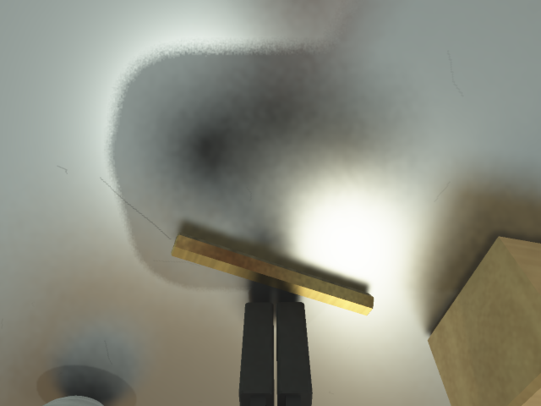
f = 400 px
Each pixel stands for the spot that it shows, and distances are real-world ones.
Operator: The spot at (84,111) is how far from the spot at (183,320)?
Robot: Straight line: 0.079 meters.
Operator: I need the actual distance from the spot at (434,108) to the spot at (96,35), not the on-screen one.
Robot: Estimated: 0.078 meters.
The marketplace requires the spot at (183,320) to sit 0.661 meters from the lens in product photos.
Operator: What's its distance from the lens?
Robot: The spot at (183,320) sits about 0.141 meters away.
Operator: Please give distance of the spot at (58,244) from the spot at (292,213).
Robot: About 0.071 meters apart.
